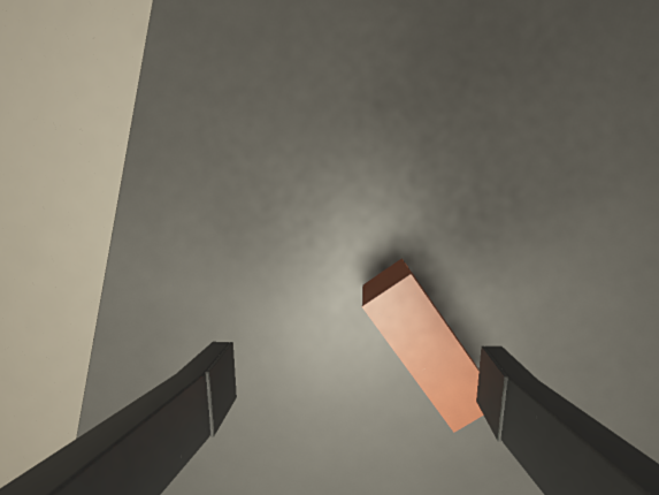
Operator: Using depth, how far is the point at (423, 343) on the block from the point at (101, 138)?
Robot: 1251 millimeters.
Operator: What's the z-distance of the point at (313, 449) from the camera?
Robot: 231 millimeters.
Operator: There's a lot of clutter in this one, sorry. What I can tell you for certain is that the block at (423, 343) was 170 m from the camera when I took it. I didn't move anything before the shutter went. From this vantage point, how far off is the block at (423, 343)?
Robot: Roughly 169 millimeters. The 170 m figure must have the wrong number or unit.
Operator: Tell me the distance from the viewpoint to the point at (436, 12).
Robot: 183 millimeters.
